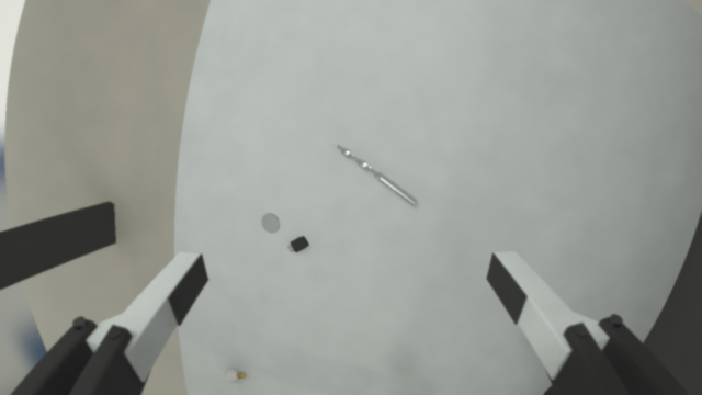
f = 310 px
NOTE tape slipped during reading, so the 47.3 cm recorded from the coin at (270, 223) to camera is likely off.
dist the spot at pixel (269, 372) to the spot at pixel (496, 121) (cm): 45.9
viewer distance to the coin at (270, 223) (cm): 35.2
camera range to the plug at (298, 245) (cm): 34.2
